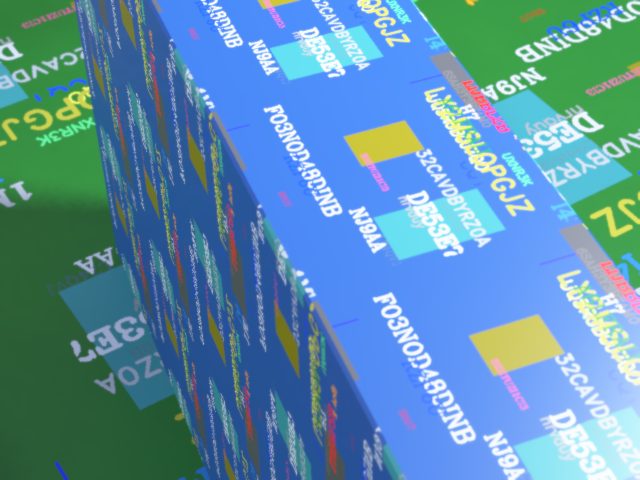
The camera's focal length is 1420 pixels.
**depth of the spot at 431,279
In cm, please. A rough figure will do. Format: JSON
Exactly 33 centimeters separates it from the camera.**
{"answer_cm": 33}

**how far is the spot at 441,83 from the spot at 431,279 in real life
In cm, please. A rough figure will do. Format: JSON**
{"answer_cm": 7}

